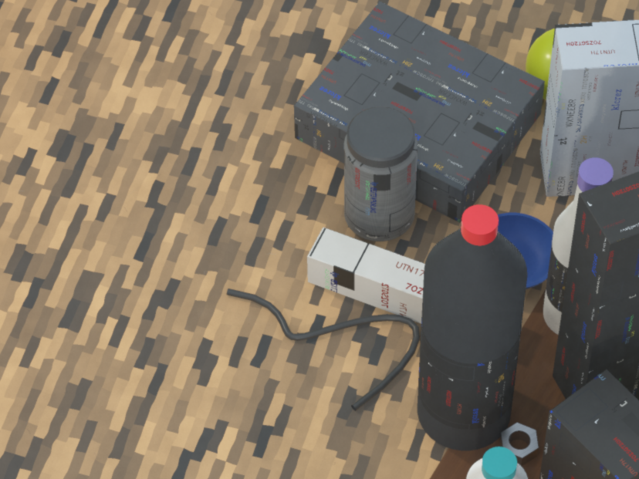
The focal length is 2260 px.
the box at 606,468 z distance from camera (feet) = 6.2
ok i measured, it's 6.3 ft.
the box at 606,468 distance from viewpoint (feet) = 6.3
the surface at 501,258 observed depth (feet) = 6.3
